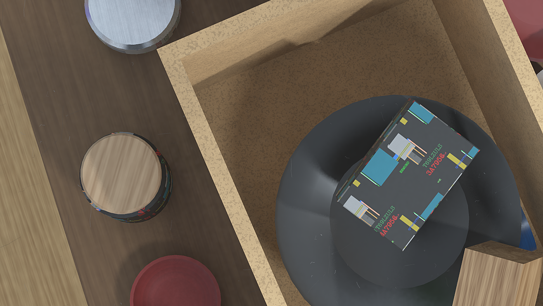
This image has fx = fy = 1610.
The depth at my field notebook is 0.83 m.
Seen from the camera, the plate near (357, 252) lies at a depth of 1.35 m.
